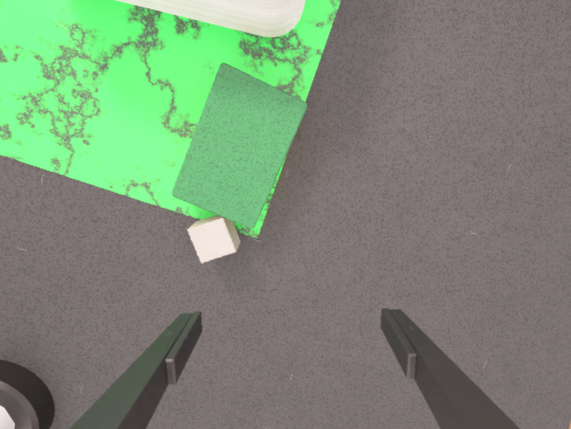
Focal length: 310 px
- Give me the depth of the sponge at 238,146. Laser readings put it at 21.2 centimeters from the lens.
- 21.2 centimeters.
